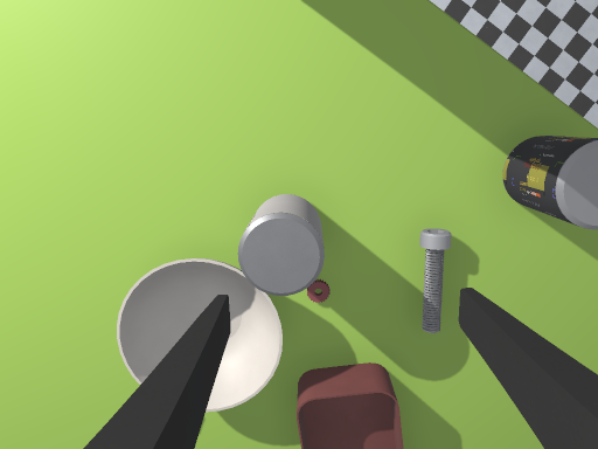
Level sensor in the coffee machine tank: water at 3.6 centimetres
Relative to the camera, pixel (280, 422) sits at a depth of 53.4 centimetres.
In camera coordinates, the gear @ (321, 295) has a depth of 48.9 centimetres.
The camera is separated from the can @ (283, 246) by 37.1 centimetres.
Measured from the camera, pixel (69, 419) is 54 centimetres away.
